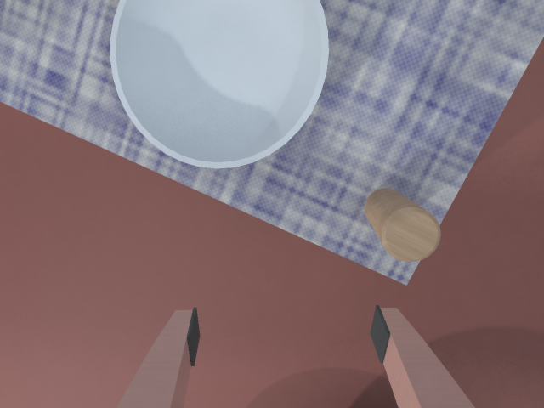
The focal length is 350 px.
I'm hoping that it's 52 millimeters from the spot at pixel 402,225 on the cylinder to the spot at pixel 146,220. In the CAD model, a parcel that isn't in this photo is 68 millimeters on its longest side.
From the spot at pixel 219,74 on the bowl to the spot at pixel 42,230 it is 149 millimeters.
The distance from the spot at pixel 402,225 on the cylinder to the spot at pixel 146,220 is 146 millimeters.
